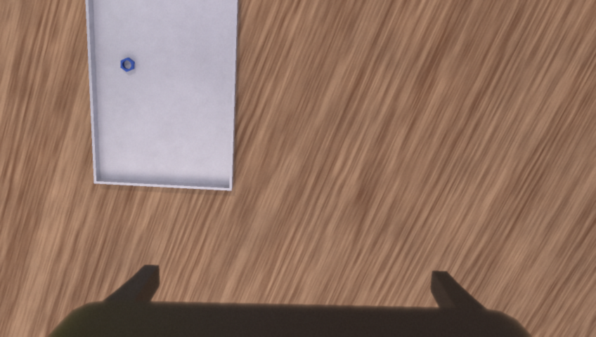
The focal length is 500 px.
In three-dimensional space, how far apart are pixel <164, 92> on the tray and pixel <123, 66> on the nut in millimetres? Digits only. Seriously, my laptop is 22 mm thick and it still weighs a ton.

36

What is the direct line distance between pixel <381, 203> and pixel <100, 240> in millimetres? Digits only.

249

